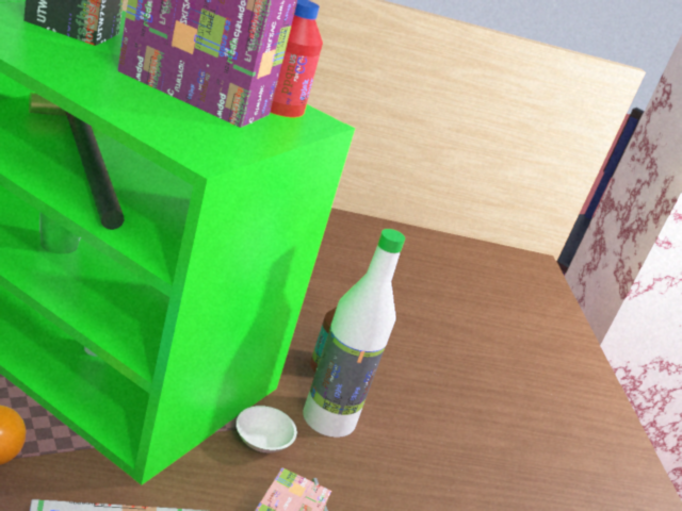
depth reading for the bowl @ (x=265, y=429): 111.9 centimetres
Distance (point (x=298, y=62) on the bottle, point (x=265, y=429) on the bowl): 48.1 centimetres
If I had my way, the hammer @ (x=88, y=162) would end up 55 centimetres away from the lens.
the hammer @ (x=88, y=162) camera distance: 98.7 centimetres
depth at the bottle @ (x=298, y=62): 94.2 centimetres
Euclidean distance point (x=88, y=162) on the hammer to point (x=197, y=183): 24.9 centimetres
